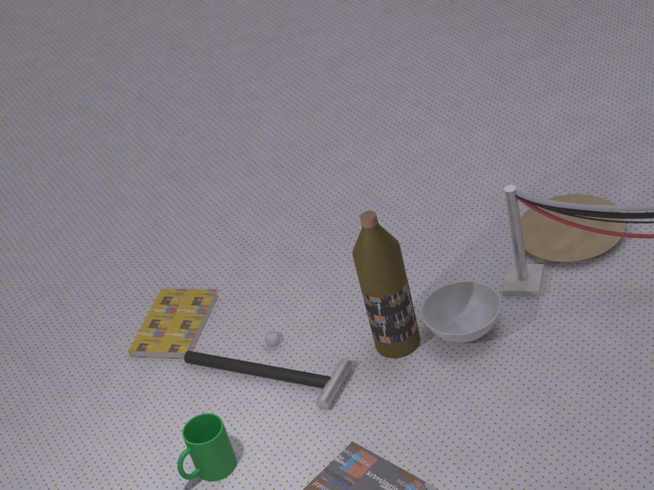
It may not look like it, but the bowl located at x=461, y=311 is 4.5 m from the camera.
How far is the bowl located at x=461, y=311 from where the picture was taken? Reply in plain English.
The stated value is 4.5 m.
